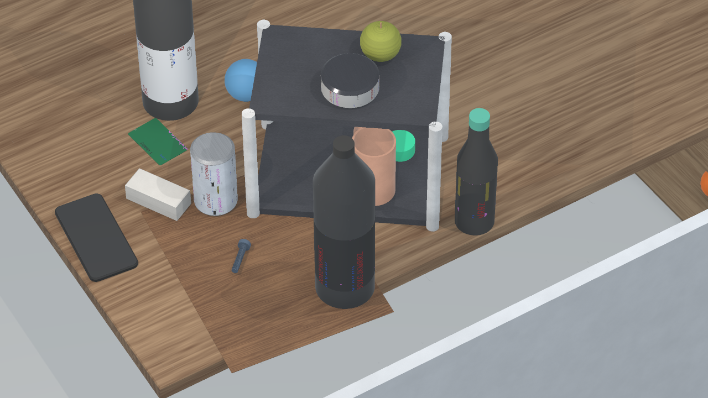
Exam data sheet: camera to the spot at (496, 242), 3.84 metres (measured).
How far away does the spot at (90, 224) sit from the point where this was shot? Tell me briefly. Depth: 3.04 metres.
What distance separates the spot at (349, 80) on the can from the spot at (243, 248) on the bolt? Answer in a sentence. I get 0.24 metres.
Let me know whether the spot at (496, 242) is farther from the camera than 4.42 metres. No.
